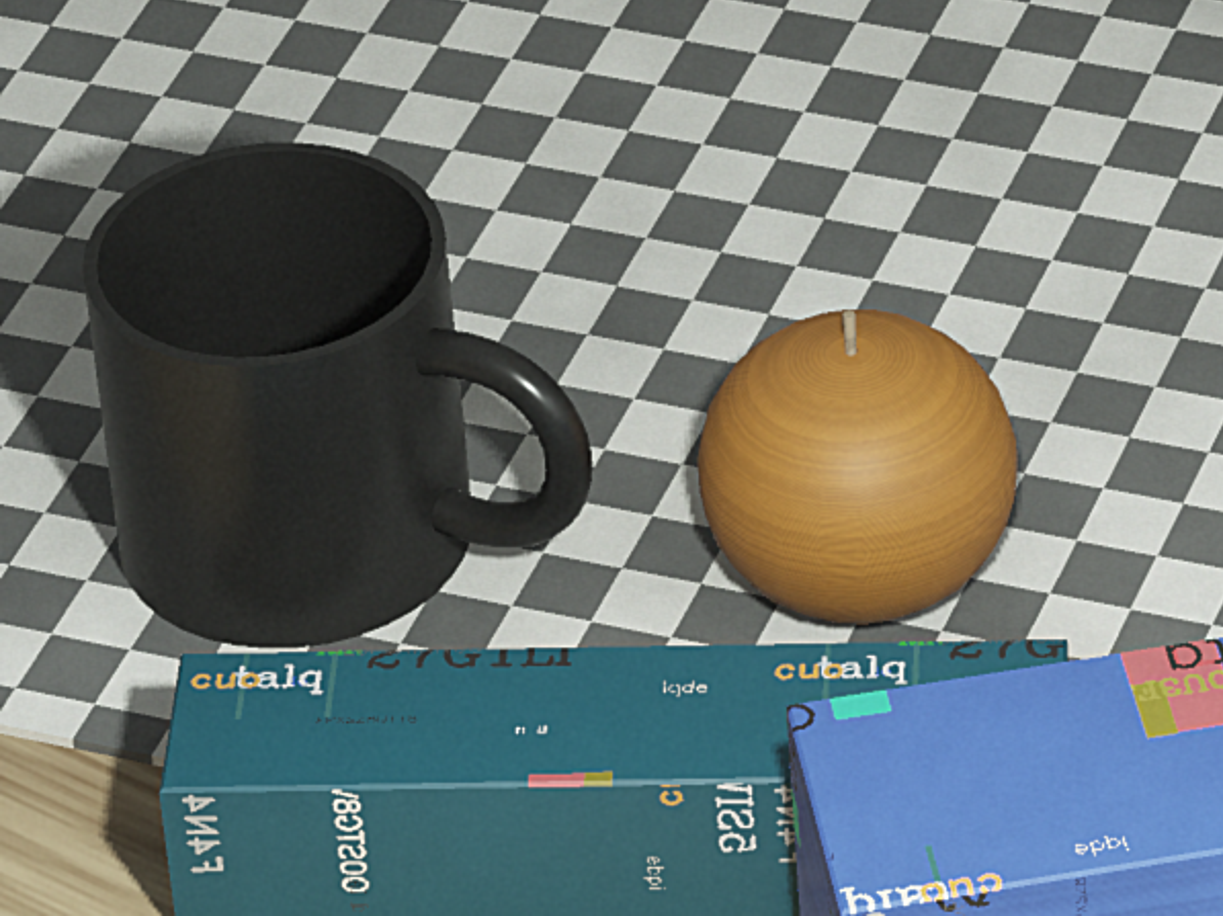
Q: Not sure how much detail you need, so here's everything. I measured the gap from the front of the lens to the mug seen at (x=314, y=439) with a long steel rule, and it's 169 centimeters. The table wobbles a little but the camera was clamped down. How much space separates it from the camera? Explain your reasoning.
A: Distance ≈ 169.0 cm (as stated)
There's nothing to calculate: the depth is 169.0 cm.
